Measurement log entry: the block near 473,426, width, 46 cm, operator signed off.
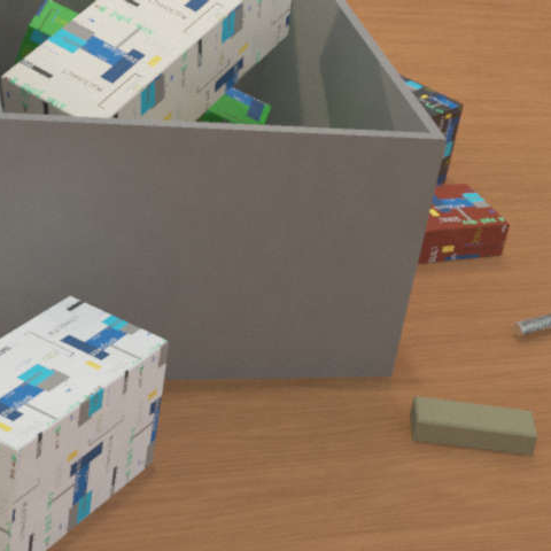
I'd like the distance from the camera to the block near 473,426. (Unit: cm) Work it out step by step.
46 cm can't be right, so I'll go by the picture.
True size ≈ 2.7 cm
Edges: (470, 446), (476, 404)
Size in the image = √((476 - 470)² + (446 - 404)²) = 42 px
Focal length ≈ 1420 px
Distance from the camera = focal length × true size / size in the image = 1420 × 2.7 / 42 = 91.3 cm
